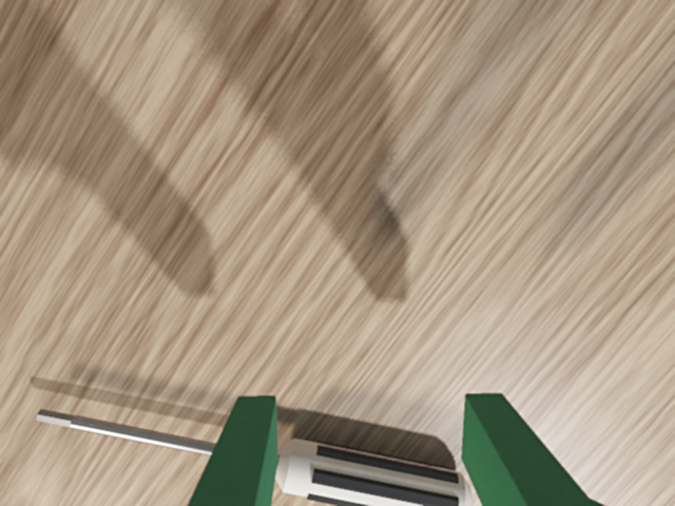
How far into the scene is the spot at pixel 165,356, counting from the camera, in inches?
5.8

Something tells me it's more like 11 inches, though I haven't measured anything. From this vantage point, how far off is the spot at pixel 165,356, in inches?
5.8

